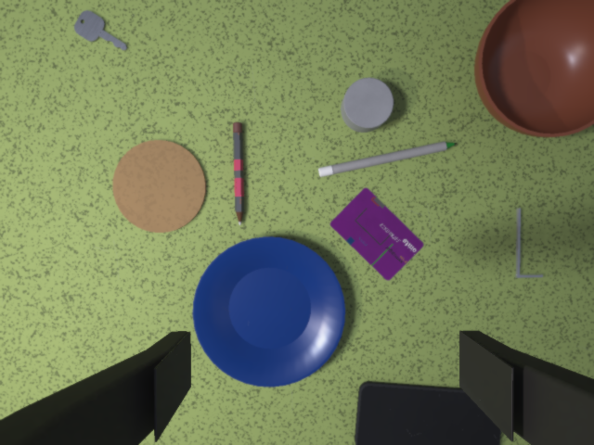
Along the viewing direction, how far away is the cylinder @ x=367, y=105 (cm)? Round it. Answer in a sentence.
The distance from the camera to the cylinder @ x=367, y=105 is 39 centimeters.
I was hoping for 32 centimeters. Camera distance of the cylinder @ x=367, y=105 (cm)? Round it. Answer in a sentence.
In camera coordinates, the cylinder @ x=367, y=105 has a depth of 39 centimeters.
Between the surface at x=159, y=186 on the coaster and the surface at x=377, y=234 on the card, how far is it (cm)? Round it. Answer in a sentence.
The Euclidean distance from the surface at x=377, y=234 on the card to the surface at x=159, y=186 on the coaster measures 23 centimeters.
